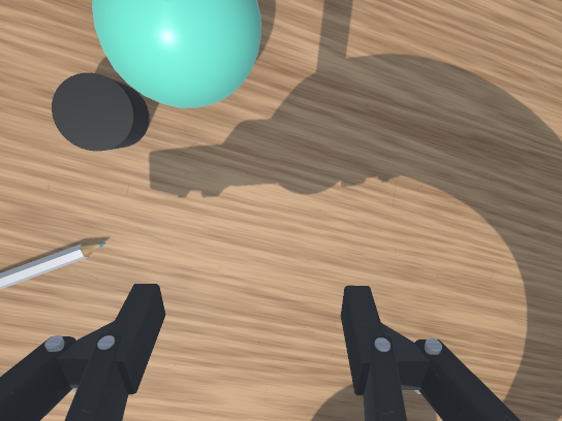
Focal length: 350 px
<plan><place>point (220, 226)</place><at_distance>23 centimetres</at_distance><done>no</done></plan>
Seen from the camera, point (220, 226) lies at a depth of 20 centimetres.
